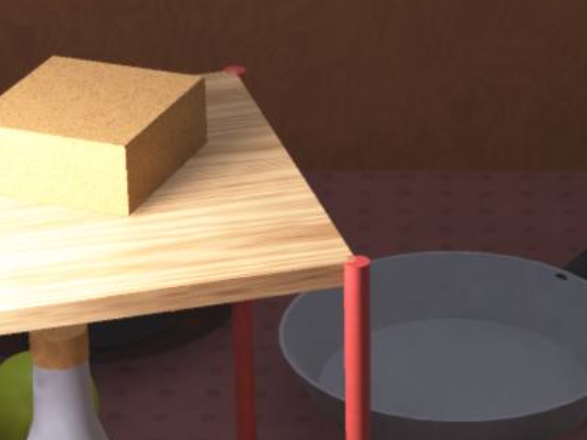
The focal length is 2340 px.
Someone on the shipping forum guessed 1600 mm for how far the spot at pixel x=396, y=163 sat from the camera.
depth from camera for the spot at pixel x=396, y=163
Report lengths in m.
2.129m
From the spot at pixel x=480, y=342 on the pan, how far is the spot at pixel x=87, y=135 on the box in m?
0.582m
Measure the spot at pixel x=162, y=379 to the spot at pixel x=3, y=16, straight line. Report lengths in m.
0.568m
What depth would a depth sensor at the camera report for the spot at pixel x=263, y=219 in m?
1.141m
